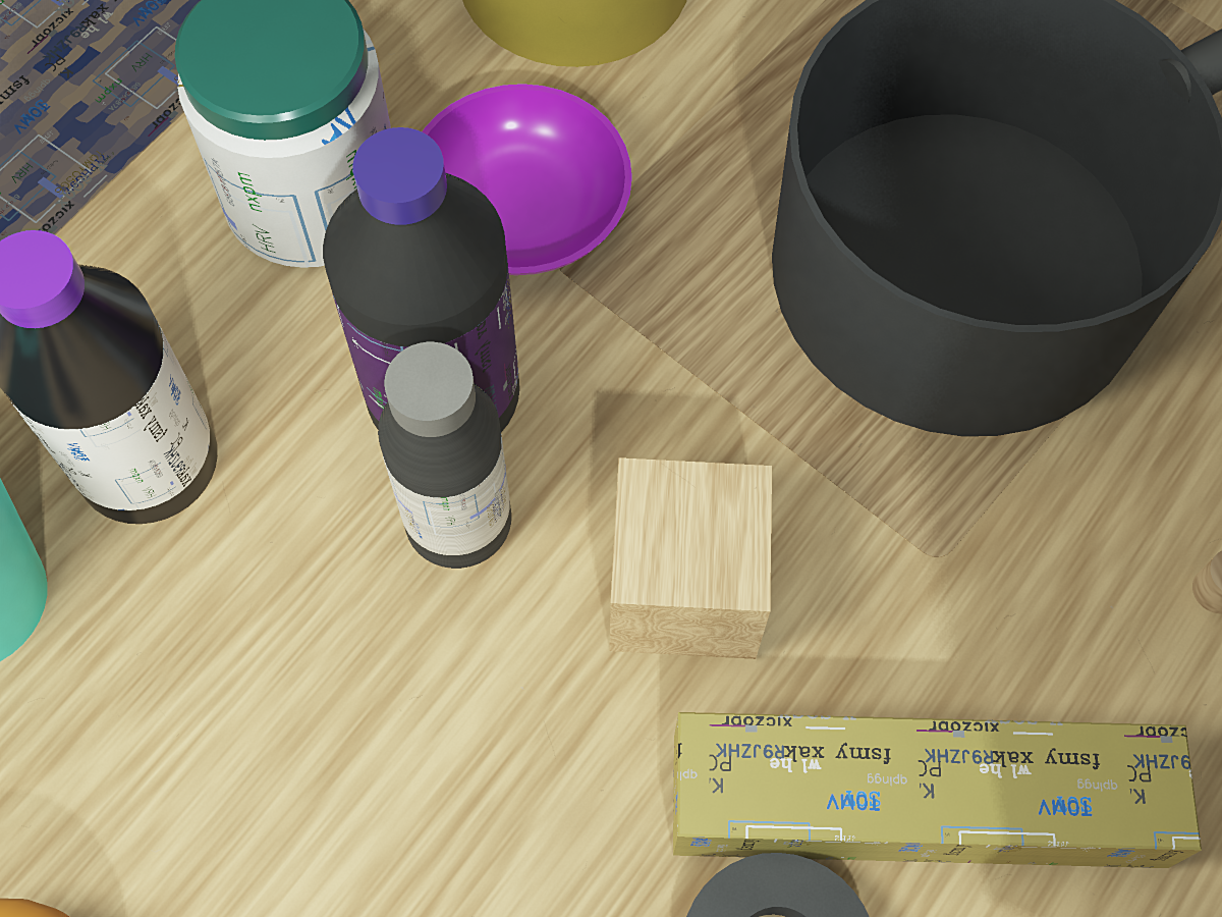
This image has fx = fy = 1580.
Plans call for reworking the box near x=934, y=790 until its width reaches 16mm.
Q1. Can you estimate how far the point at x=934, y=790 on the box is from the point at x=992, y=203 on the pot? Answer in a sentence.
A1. A string stretched from the point at x=992, y=203 on the pot to the point at x=934, y=790 on the box would measure 278mm.

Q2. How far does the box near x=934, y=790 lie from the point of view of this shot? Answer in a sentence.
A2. The box near x=934, y=790 sits 567mm from the camera.

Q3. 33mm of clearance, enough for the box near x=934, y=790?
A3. No

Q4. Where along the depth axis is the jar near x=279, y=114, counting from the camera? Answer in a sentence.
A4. The camera is separated from the jar near x=279, y=114 by 601mm.

